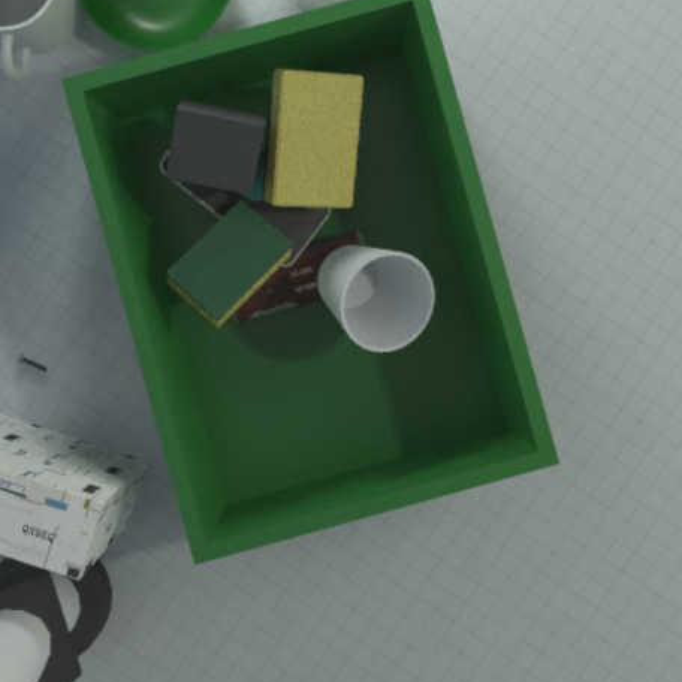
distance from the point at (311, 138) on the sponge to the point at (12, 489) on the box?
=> 36.3 centimetres
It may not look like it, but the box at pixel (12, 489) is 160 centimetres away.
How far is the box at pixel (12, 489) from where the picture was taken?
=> 160 centimetres
